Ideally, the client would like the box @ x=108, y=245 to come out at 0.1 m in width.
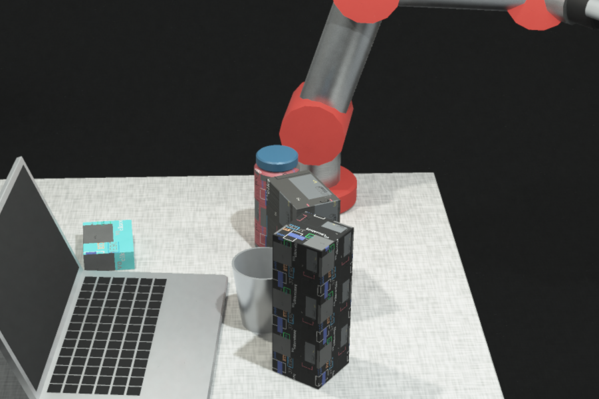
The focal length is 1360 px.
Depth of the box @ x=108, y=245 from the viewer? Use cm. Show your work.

Physical size ≈ 6.8 cm
Opposite edges: (83, 247), (132, 244)
Size in the image = √((132 − 83)² + (247 − 244)²) = 49 px
Depth = focal length × physical size / size in the image = 1360 × 6.8 / 49 = 188.7 cm
